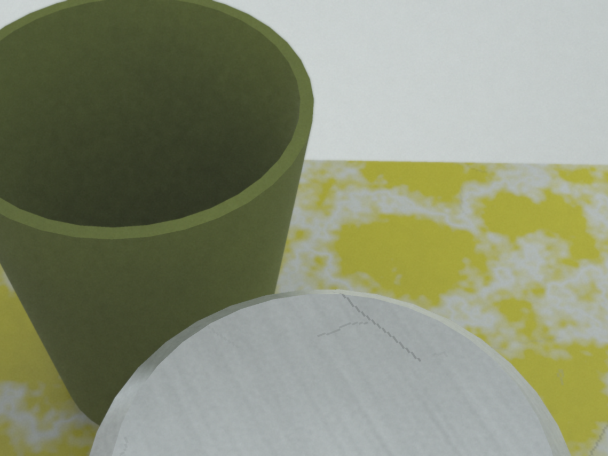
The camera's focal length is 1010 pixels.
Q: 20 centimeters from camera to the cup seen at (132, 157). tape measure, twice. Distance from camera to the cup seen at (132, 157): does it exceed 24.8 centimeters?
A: No.
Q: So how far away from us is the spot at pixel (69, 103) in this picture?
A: 18.6 centimeters.
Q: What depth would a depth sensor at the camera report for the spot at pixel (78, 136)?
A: 19.1 centimeters.
